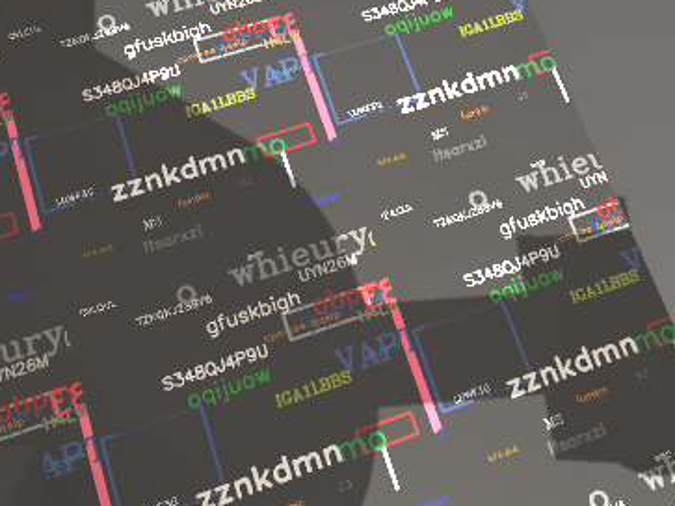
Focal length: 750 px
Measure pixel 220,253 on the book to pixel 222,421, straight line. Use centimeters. 3.1 centimetres.
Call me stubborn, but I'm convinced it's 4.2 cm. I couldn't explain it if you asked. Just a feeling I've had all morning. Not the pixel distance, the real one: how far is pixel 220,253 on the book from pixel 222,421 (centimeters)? 3.1 centimetres.
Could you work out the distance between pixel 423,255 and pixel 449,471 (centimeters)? 4 centimetres.
